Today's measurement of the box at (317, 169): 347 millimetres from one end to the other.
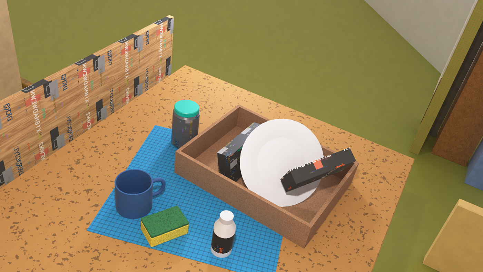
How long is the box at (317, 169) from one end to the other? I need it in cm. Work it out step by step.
Physical span: about 34.7 cm (from the question)
There's nothing to calculate: the length is 34.7 cm.
